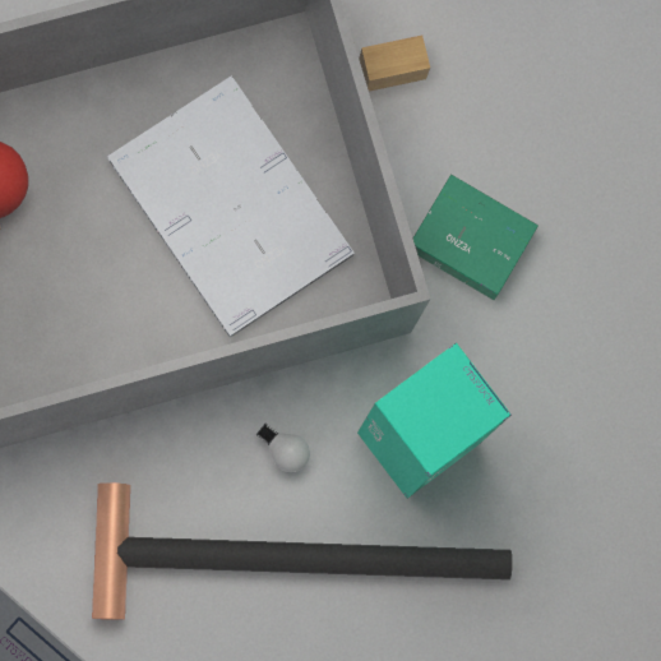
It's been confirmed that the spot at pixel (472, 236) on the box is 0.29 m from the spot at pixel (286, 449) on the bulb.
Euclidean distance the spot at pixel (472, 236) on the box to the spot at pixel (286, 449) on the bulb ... 0.29 m
